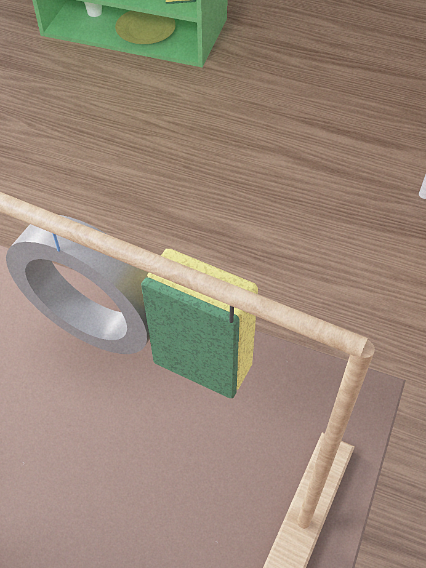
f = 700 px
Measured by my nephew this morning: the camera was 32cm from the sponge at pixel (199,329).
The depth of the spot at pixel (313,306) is 133.6cm.
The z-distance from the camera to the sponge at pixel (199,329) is 32cm.
